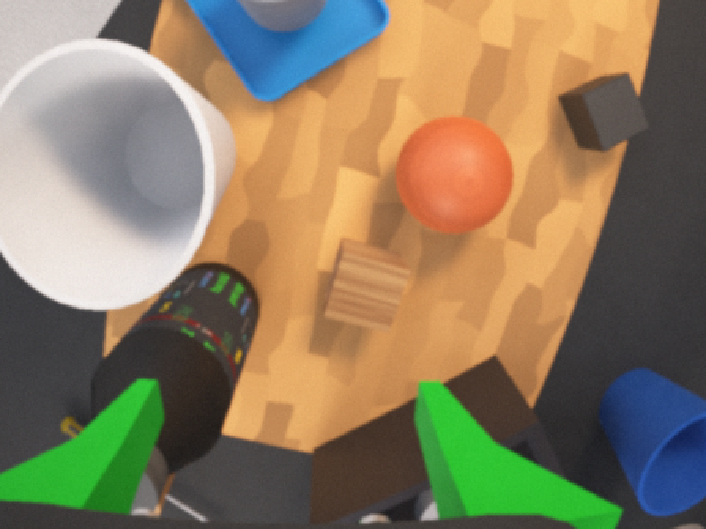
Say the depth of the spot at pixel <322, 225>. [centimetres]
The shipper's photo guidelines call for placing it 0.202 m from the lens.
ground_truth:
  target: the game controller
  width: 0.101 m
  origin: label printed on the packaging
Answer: 27.6
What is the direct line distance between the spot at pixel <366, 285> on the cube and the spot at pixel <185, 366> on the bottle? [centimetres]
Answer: 10.5
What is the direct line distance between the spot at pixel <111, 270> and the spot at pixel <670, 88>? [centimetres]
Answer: 31.7
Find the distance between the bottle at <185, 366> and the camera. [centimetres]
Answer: 17.2
